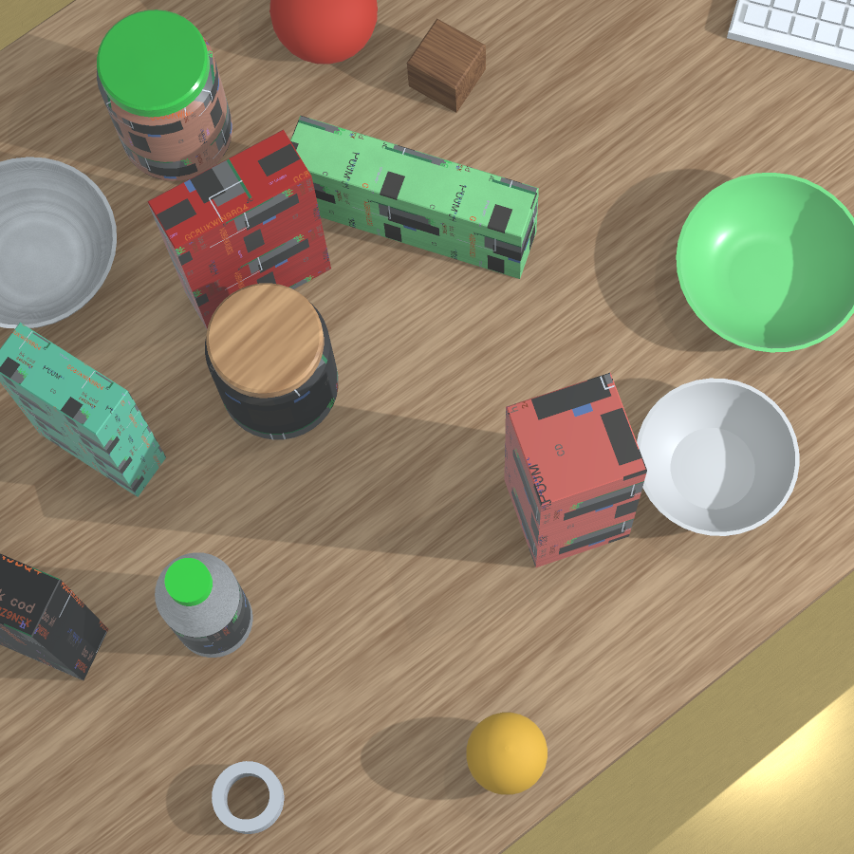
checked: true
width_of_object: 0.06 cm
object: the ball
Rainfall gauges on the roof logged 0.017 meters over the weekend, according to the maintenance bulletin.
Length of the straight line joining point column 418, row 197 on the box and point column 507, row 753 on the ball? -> 0.4 meters
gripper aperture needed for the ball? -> That 0.06 cm doesn't fit this picture. I'd estimate 0.06 meters.
